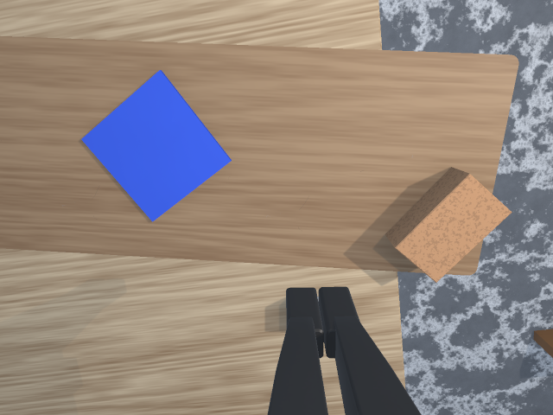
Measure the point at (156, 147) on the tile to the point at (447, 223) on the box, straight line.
Approximately 10.9in
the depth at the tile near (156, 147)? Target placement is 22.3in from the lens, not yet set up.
Approximately 13.6in
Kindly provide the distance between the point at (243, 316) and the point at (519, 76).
Approximately 46.4in
